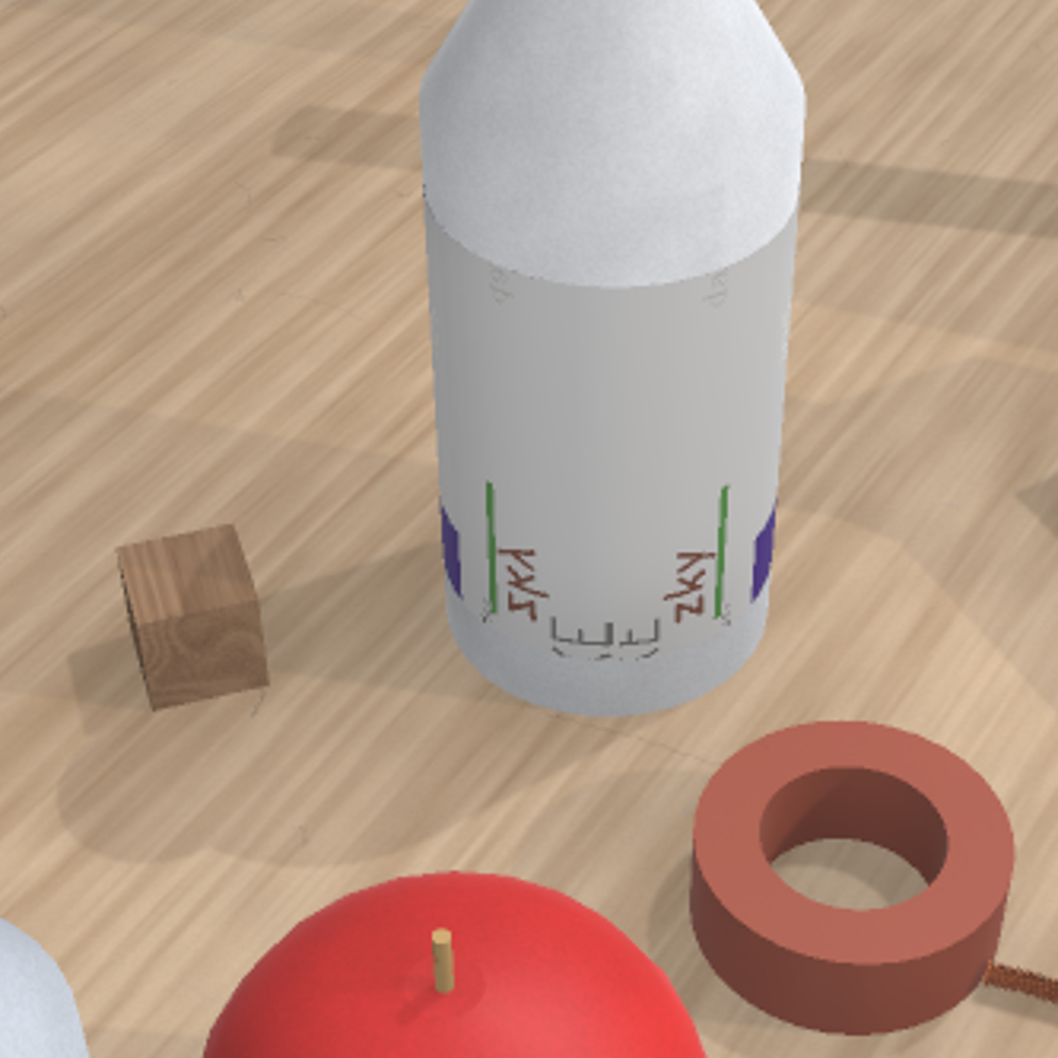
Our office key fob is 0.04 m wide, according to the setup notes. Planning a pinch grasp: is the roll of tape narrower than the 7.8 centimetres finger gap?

Yes

